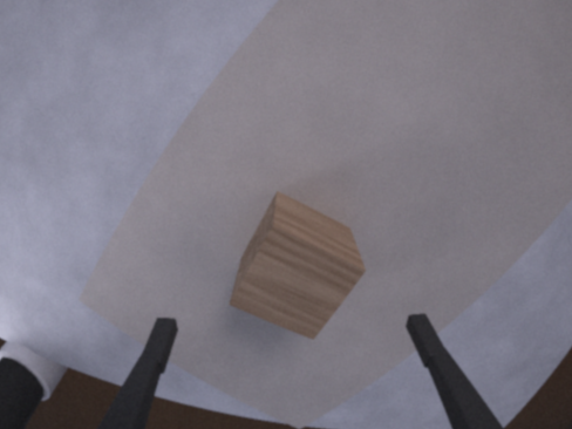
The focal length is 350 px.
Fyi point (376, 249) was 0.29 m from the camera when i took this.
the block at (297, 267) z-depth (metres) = 0.22
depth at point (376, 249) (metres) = 0.29
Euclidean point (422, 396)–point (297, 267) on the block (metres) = 0.296
